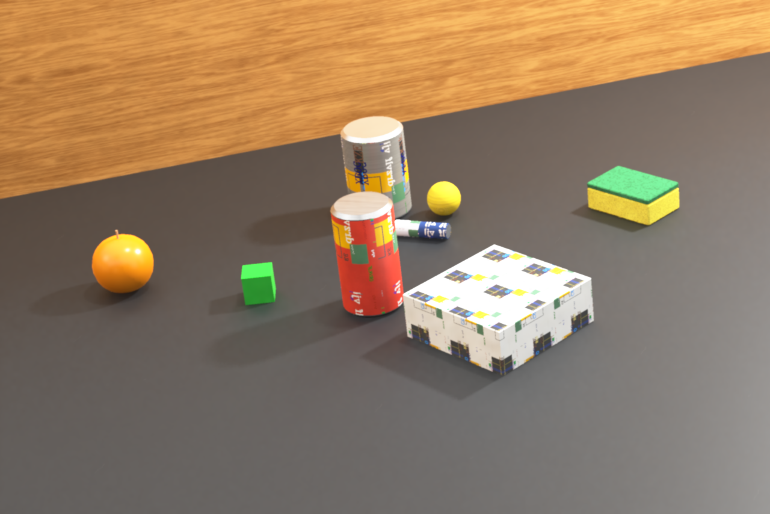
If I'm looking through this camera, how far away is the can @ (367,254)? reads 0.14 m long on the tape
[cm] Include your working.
Physical span = 14.0 cm (given)
Opposite edges: (359, 192), (375, 316)
Span in pixels = √((375 - 359)² + (316 - 192)²) = 125 px
Focal length ≈ 1790 px
Depth = focal length × physical span / span in pixels = 1790 × 14.0 / 125 = 200.5 cm
